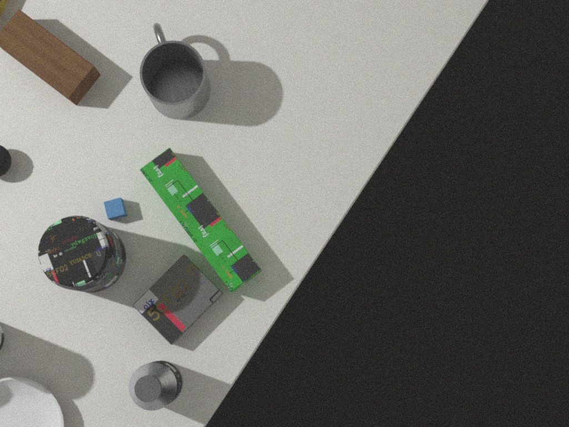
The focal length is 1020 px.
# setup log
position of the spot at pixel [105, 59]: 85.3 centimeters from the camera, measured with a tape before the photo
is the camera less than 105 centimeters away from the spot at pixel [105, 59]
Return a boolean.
true

